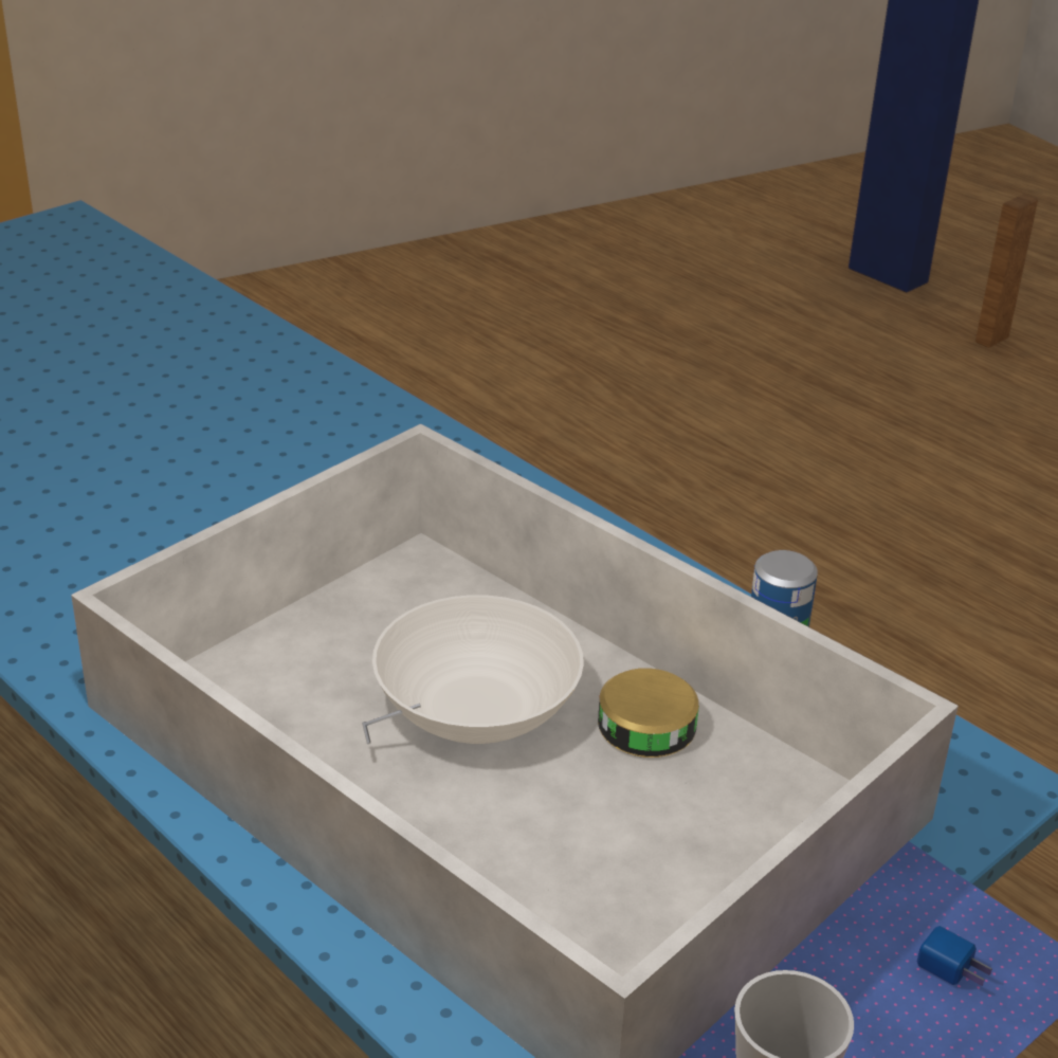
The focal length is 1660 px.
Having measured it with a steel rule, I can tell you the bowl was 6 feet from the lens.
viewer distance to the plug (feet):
5
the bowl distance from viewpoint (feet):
6
